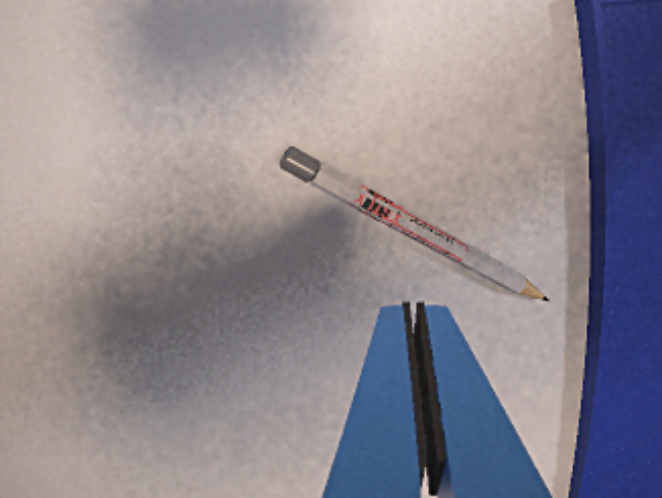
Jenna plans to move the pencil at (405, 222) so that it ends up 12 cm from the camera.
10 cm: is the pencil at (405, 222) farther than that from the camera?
yep
